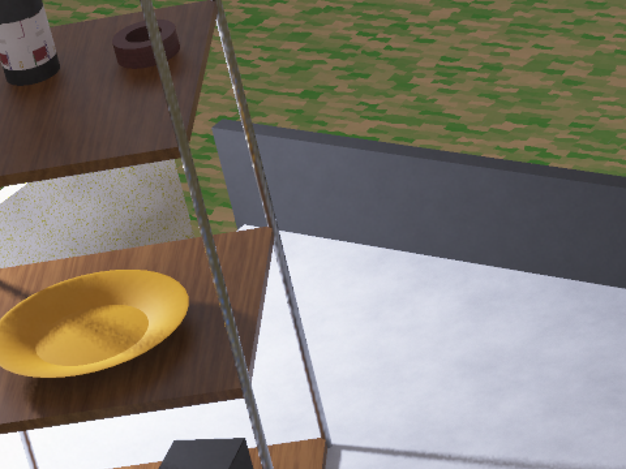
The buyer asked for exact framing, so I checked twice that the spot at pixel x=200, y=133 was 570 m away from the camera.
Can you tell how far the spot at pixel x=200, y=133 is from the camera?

It looks closer to 567 centimetres, so I'd double-check that 570 m.

